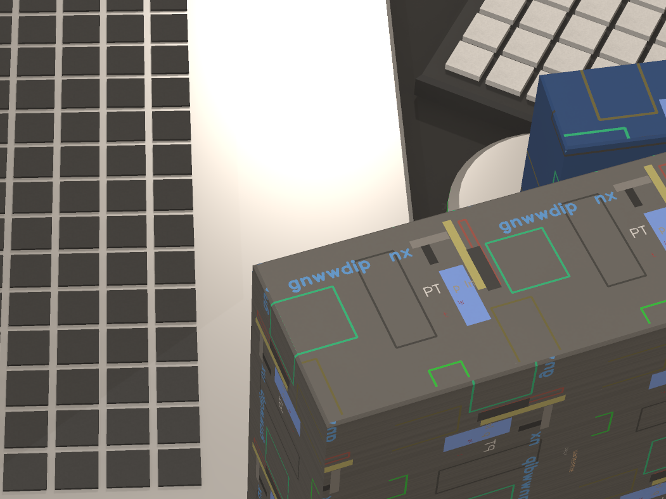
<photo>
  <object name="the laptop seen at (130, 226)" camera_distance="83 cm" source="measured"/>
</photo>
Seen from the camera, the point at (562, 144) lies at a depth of 67.2 cm.
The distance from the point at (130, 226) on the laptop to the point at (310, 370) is 32.8 cm.
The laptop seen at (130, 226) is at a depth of 83 cm.
